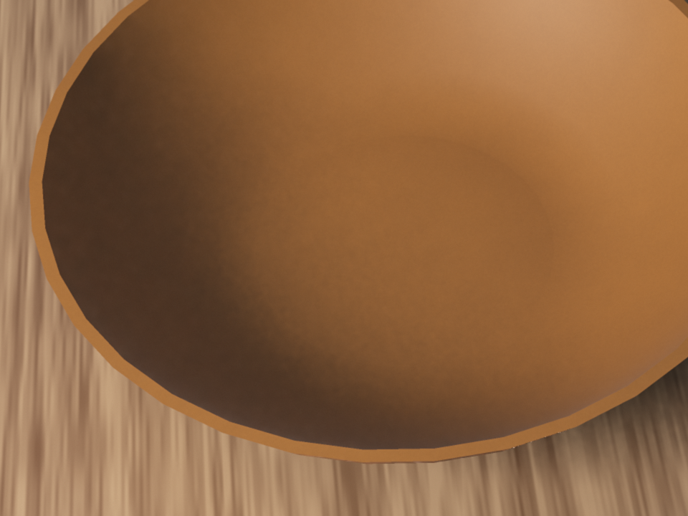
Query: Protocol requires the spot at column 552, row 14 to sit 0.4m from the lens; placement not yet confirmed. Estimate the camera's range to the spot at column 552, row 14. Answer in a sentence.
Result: Its depth is about 0.47m.
